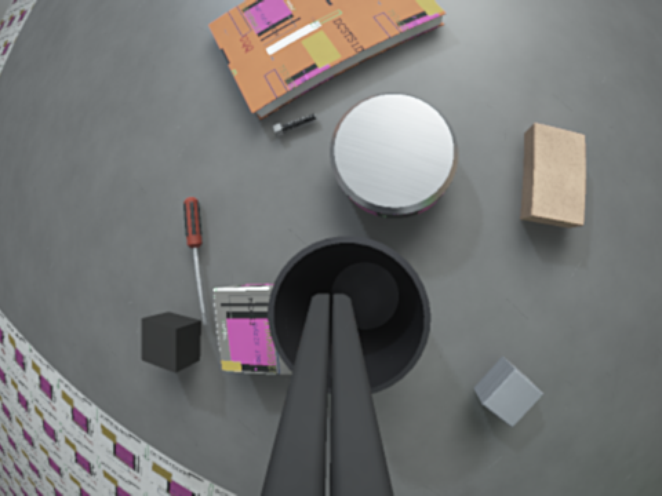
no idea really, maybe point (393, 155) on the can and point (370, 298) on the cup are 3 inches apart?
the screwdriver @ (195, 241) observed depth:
10.2 inches
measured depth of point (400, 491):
9.2 inches
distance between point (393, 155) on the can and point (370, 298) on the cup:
4 inches
